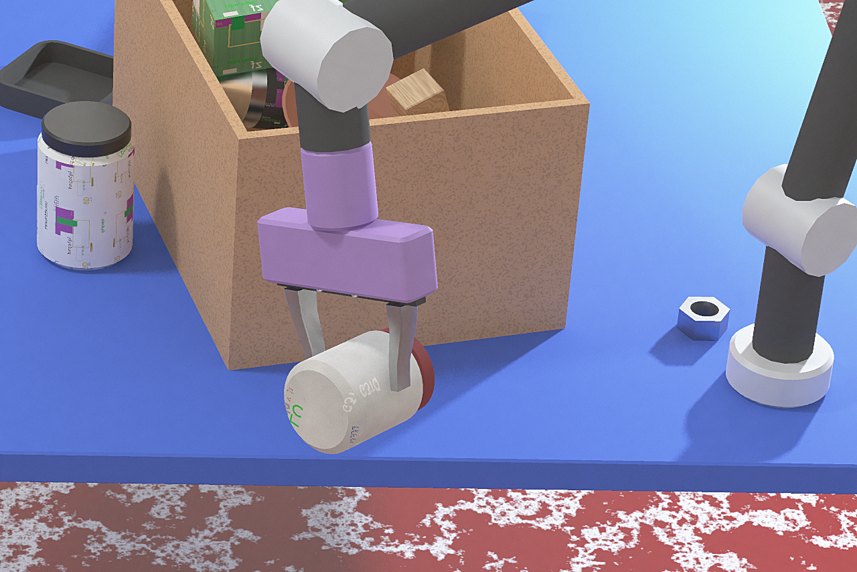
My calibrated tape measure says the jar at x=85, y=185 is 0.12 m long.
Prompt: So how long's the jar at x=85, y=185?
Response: 0.12 m

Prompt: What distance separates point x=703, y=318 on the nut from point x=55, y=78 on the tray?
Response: 0.58 m

